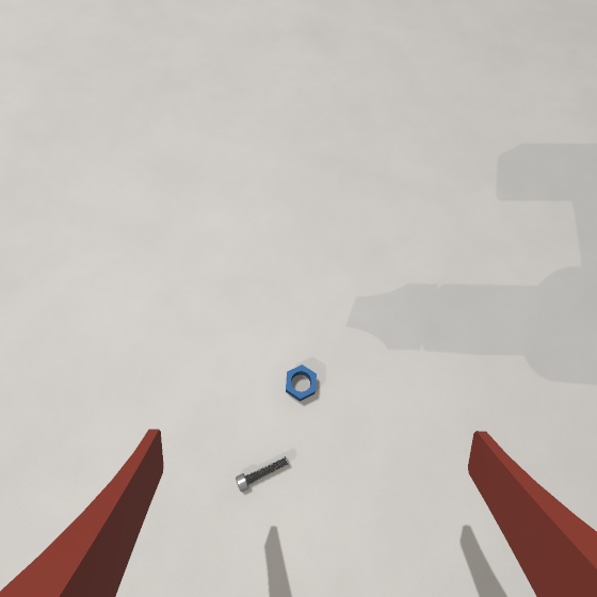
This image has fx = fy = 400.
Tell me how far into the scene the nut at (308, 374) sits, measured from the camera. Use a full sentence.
The nut at (308, 374) has a depth from the camera of 8.4 inches.
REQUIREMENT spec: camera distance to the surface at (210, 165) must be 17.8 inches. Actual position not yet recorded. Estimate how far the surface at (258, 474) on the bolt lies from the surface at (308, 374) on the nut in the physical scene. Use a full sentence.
The straight-line distance between the surface at (308, 374) on the nut and the surface at (258, 474) on the bolt is 2.2 inches.
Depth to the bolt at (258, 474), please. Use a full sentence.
The depth at the bolt at (258, 474) is 7.7 inches.
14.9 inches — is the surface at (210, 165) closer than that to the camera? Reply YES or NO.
YES
